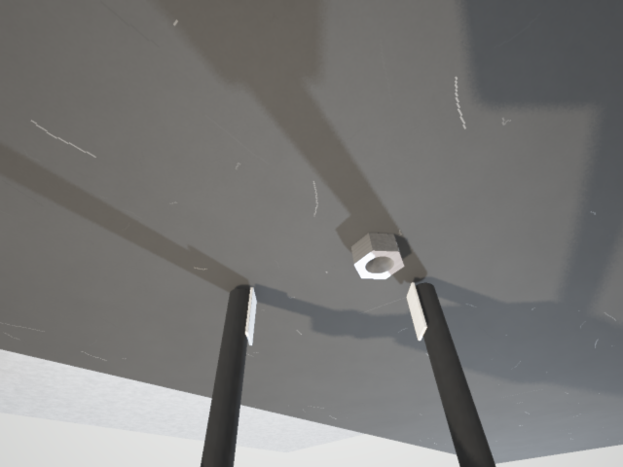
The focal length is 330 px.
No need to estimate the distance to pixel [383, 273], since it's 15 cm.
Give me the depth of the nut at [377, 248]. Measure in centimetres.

13.8 cm

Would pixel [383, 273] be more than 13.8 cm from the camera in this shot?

Yes

